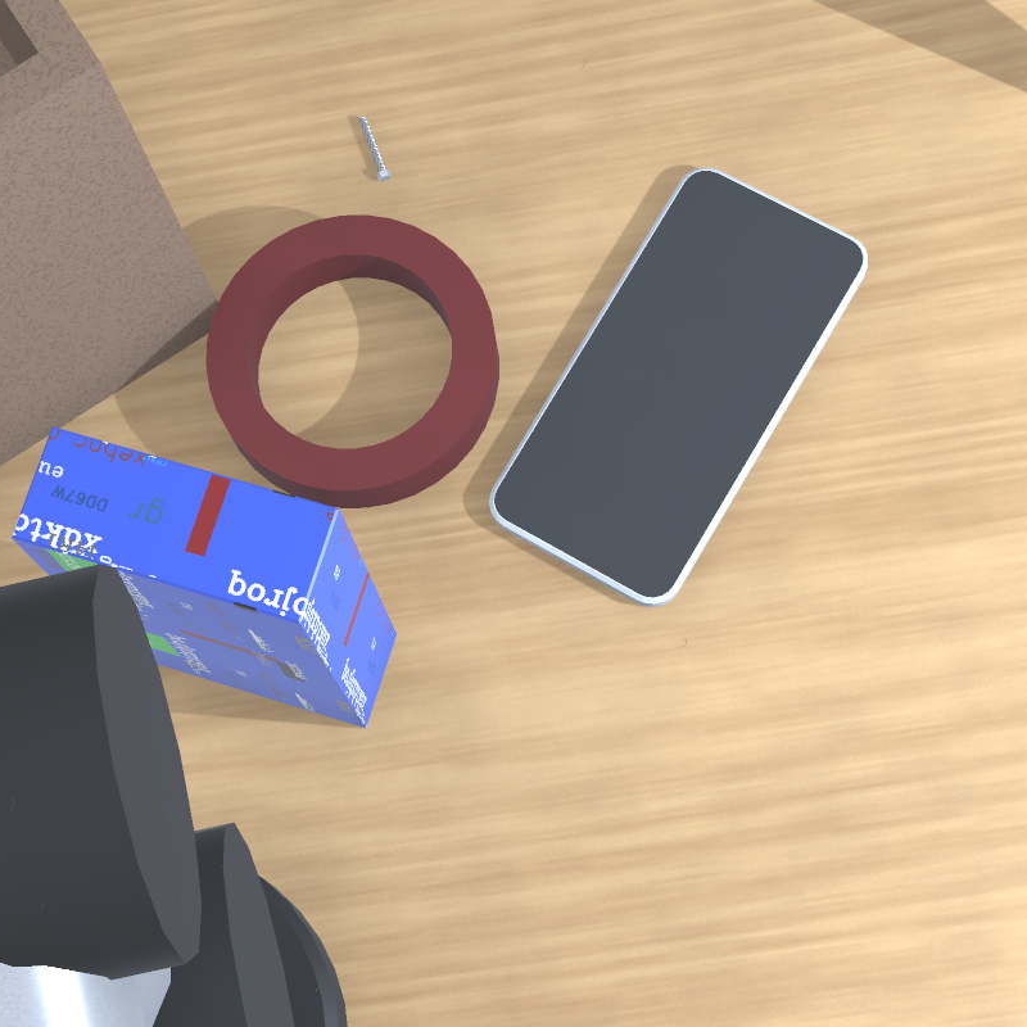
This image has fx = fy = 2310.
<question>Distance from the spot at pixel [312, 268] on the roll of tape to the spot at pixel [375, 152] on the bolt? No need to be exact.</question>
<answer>6cm</answer>
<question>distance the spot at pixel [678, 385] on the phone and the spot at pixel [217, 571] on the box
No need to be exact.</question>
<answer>24cm</answer>
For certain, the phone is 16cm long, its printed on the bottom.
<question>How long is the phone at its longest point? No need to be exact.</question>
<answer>16cm</answer>
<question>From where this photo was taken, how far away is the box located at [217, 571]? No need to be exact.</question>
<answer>68cm</answer>
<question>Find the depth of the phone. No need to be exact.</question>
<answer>85cm</answer>
